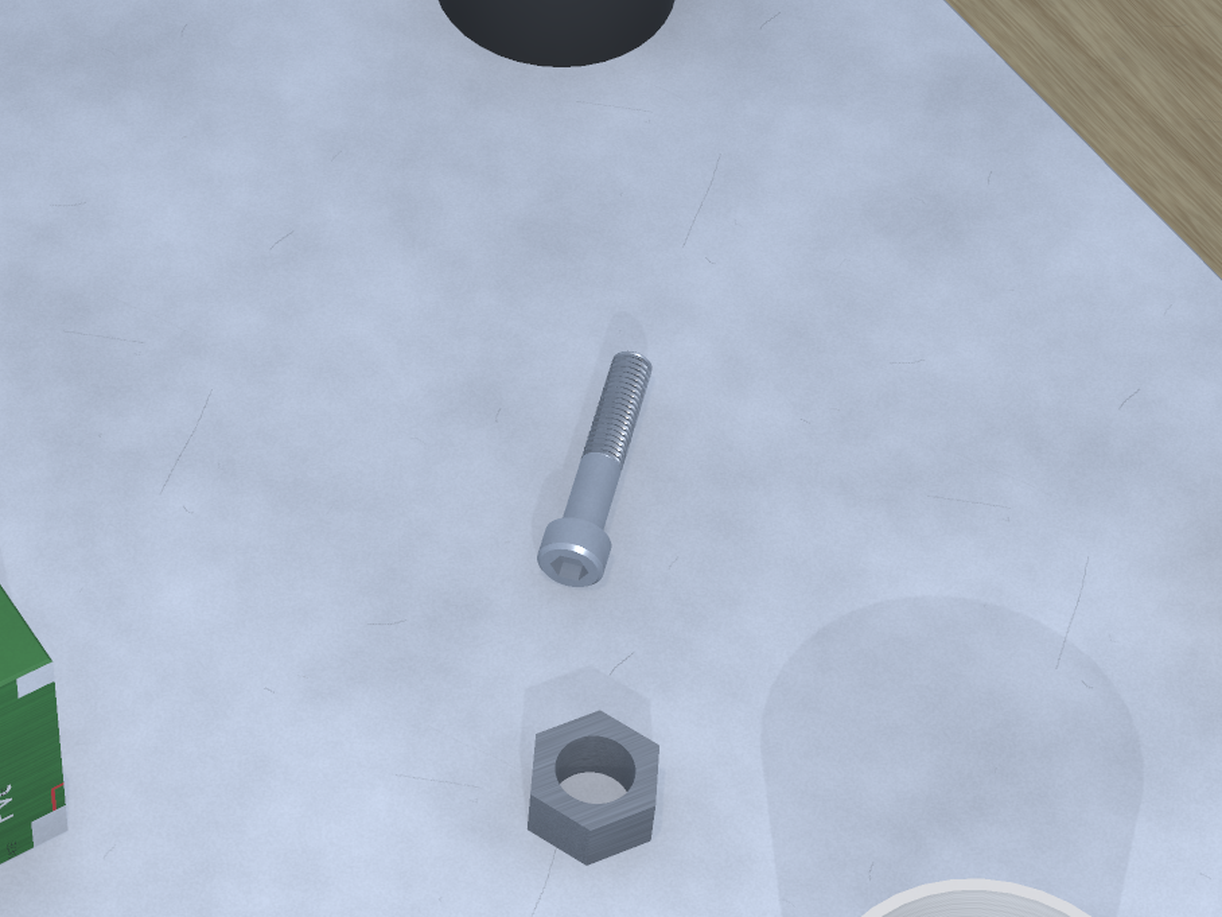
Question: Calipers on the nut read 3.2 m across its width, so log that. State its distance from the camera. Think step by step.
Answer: 3.2 m can't be right, so I'll go by the picture.
Physical size: about 3.2 cm
Edges: (532, 782), (656, 793)
Apparent size = sqrt((656 - 532)^2 + (793 - 782)^2) = 124 px
Focal length: about 3700 px
Depth = focal length * physical size / apparent size = 3700 * 3.2 / 124 = 95.5 cm
